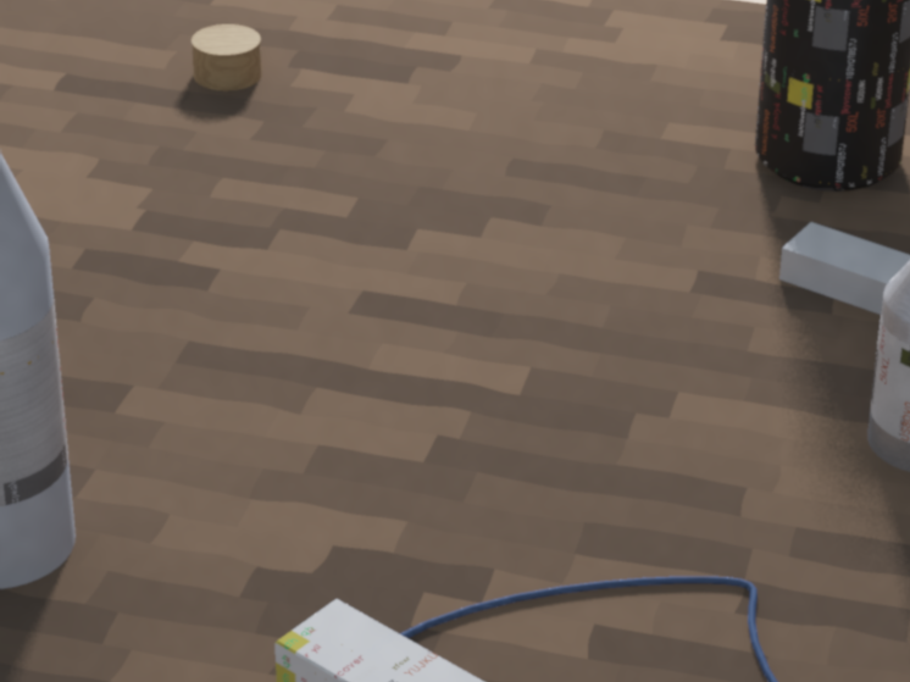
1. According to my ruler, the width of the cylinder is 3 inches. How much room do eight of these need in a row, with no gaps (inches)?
24
